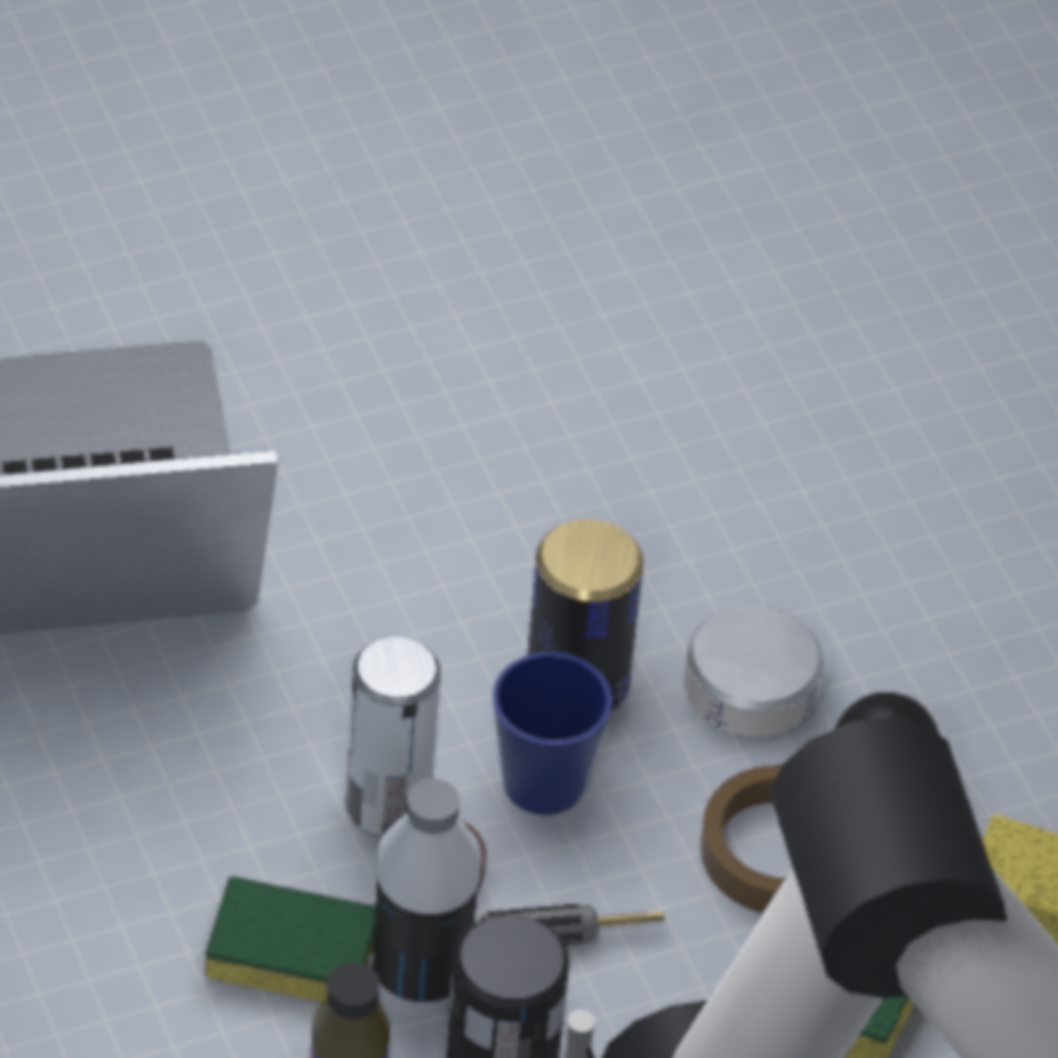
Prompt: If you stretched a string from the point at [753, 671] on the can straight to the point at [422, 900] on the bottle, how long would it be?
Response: 1.1 ft

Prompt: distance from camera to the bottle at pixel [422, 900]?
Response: 10 ft

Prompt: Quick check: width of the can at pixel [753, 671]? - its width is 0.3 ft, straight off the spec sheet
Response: 0.3 ft

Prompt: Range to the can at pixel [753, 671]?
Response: 11.6 ft

